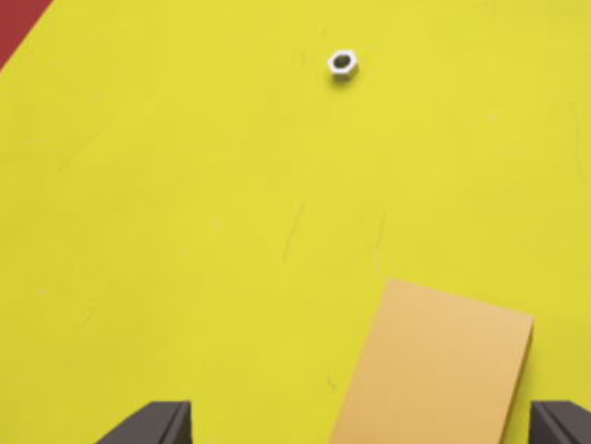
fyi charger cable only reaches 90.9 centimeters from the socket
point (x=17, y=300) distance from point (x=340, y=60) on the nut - 14.4 centimeters
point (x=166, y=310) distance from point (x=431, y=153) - 10.1 centimeters
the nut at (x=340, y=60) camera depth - 23.9 centimeters
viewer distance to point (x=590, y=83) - 20.7 centimeters
